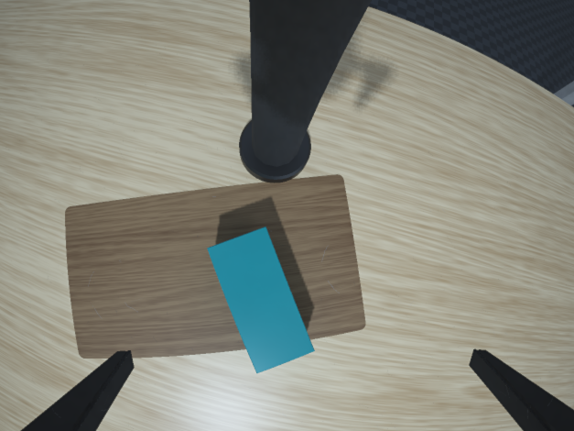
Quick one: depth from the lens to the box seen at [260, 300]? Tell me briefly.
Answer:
Roughly 32.9 centimetres.
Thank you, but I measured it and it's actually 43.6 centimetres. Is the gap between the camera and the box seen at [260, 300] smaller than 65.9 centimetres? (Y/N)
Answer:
Y.
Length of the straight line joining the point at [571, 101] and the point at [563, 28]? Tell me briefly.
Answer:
It comes to 164.2 centimetres.
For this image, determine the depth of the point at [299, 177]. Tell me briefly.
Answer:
56.3 centimetres.
